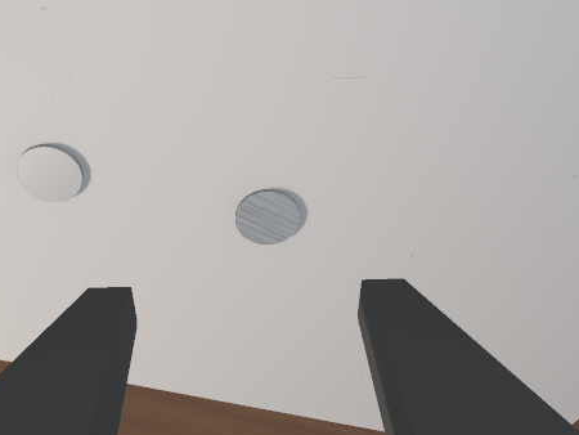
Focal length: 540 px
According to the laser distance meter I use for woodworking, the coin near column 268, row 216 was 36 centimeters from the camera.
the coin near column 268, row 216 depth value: 36 centimeters.
